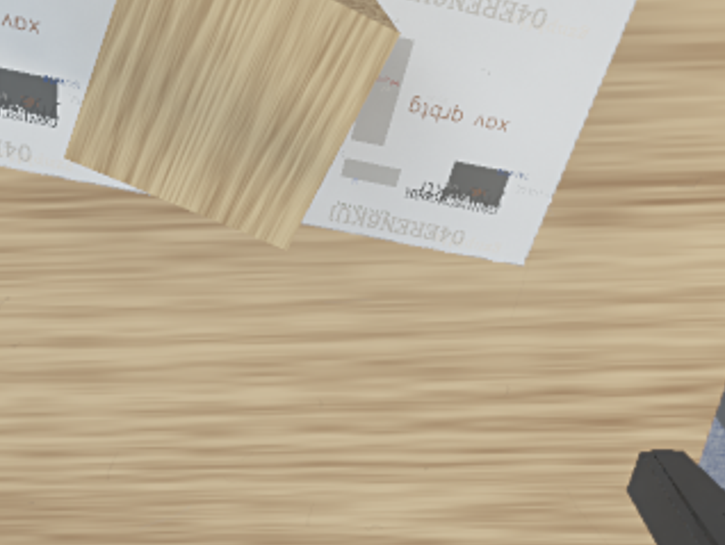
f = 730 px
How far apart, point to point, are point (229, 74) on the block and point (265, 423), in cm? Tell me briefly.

The Euclidean distance from point (229, 74) on the block to point (265, 423) measures 24.3 cm.

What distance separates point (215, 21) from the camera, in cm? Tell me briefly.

Point (215, 21) is at a depth of 13.5 cm.

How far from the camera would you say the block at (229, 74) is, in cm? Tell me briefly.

In camera coordinates, the block at (229, 74) has a depth of 14 cm.

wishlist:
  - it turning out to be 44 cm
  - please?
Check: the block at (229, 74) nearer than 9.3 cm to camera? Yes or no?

no

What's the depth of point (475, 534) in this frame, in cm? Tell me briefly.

Seen from the camera, point (475, 534) lies at a depth of 40.5 cm.

